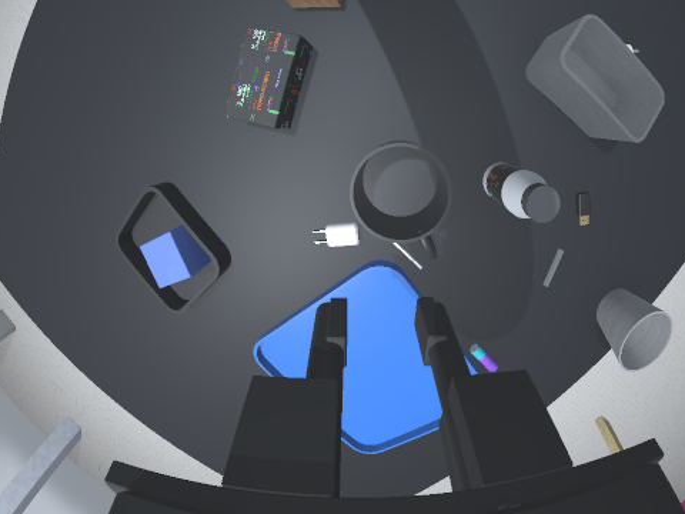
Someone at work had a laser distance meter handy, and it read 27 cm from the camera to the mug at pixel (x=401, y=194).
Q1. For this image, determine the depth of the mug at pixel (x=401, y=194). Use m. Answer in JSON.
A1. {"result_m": 0.27}

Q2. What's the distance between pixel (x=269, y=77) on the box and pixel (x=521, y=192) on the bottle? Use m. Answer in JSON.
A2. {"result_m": 0.189}

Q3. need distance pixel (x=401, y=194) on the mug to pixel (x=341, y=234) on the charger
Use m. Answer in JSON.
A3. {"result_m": 0.059}

